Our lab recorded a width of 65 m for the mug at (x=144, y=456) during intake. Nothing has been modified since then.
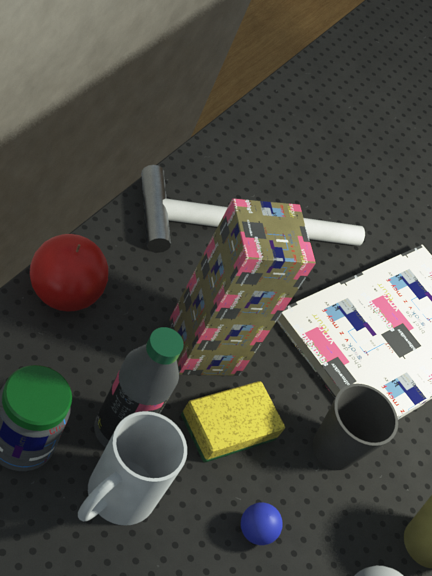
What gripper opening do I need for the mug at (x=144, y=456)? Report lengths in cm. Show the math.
65 m can't be right, so I'll go by the picture.
Distance ≈ 86.6 cm
Edges: (101, 456), (165, 490)
Size in pixels = √((165 - 101)² + (490 - 456)²) = 72 px
Focal length ≈ 980 px
Real size = distance × size in pixels / focal length = 86.6 × 72 / 980 = 6.4 cm
